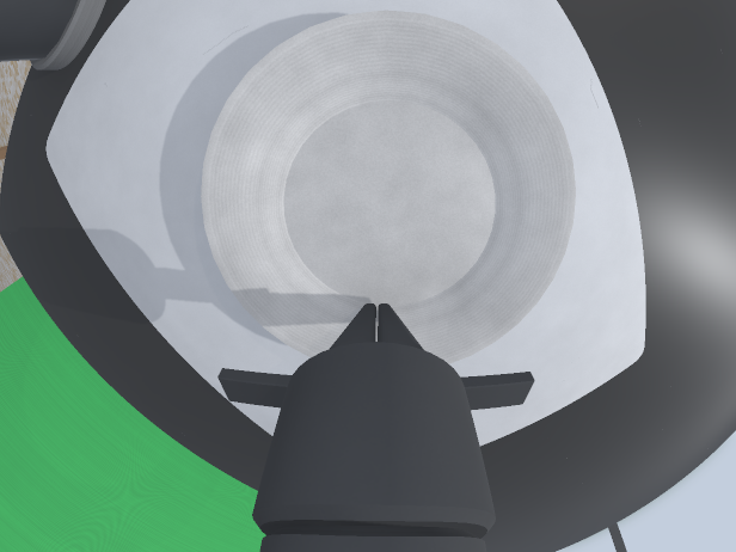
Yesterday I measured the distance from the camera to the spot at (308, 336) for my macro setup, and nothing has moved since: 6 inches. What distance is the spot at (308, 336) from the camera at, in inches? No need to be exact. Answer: 6 inches
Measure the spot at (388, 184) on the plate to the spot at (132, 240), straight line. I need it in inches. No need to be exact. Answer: around 6 inches
